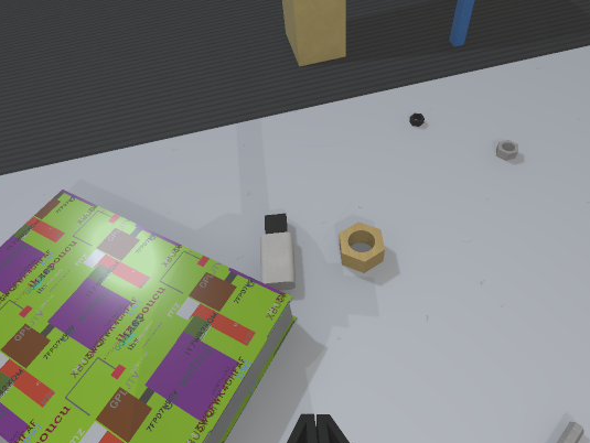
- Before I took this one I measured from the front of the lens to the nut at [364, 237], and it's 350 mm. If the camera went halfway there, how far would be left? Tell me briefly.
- That comes to 175 mm.
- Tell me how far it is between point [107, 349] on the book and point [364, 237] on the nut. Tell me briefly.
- Straight line: 207 mm.
